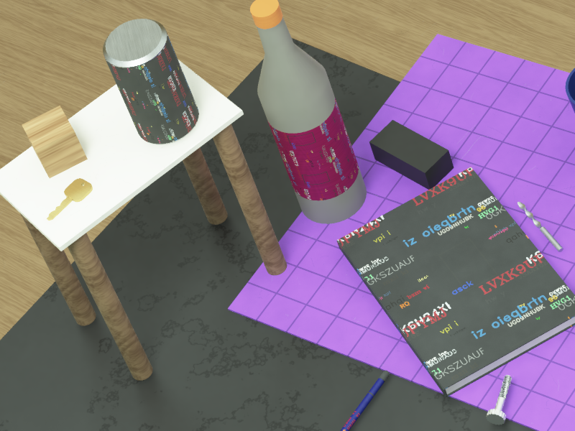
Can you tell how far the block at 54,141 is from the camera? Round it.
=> About 233 cm from the camera.
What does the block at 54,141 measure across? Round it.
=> Maybe 4 cm.
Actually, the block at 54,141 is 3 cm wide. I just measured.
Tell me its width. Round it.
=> The answer is 3 cm.
